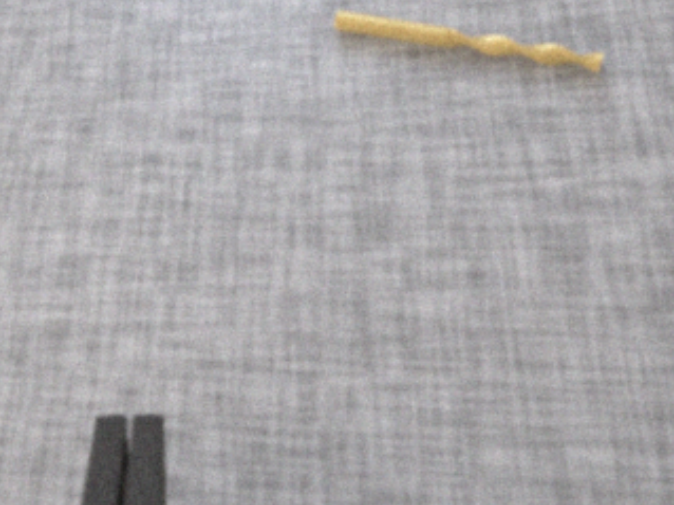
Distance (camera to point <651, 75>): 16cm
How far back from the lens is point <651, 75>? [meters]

0.16

